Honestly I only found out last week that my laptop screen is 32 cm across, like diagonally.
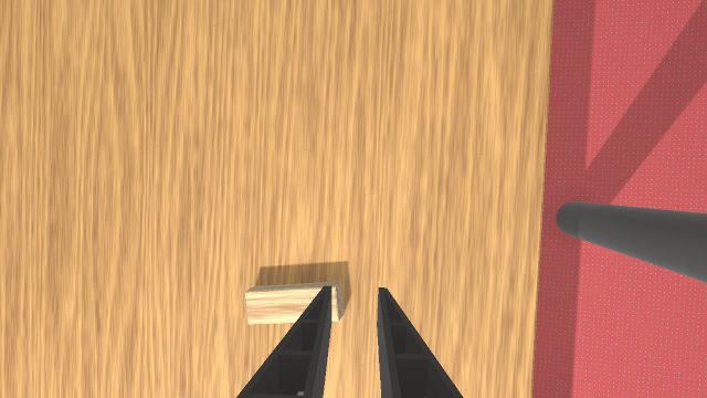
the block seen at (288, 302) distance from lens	40.3 cm
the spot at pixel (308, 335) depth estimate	12.5 cm
